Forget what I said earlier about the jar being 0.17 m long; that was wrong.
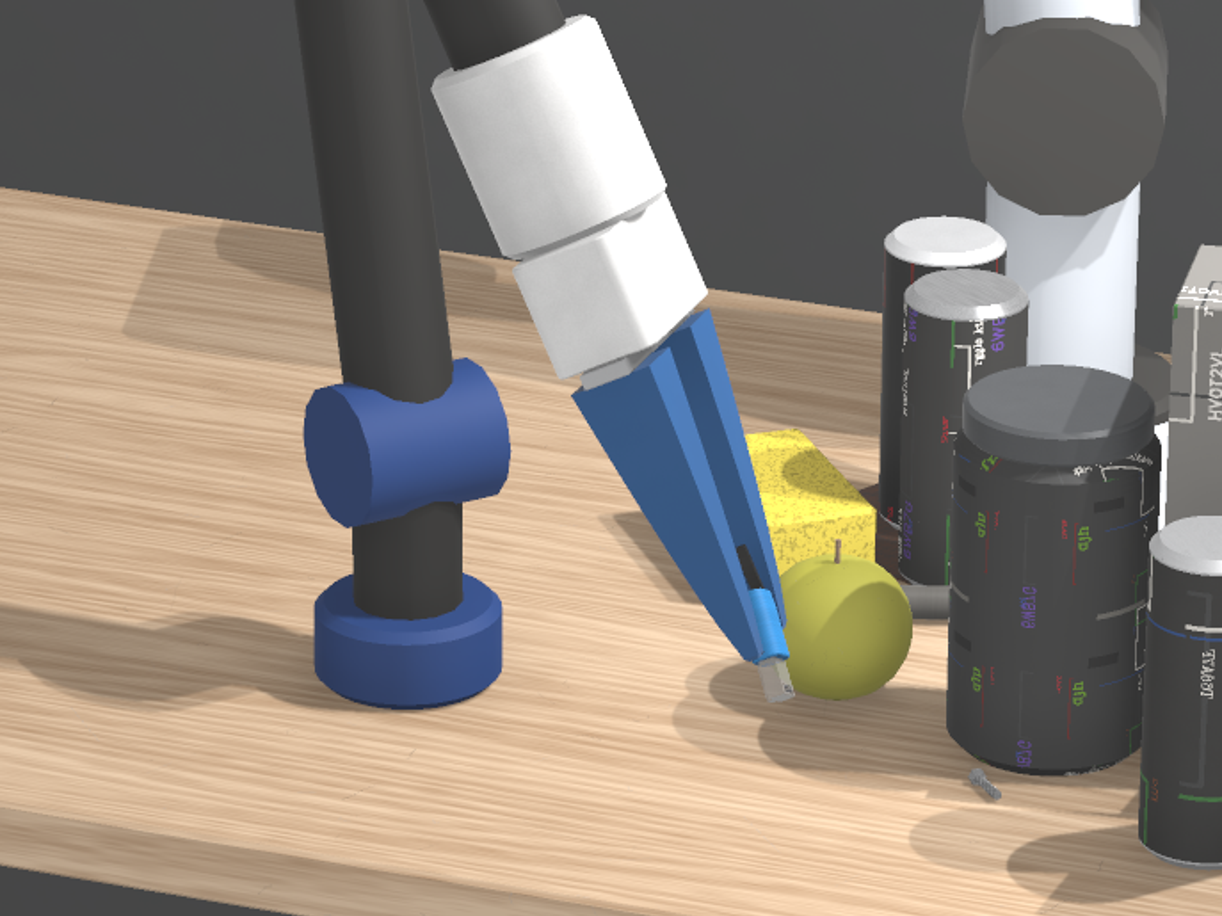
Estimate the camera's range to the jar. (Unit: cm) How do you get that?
Actual span ≈ 16.7 cm
Edge pixels: (1048, 776), (1059, 365)
Span in pixels = sqrt((1059 - 1048)^2 + (776 - 365)^2) = 411 px
Focal length ≈ 7000 px
Depth = focal length * actual span / span in pixels = 7000 * 16.7 / 411 = 284.4 cm
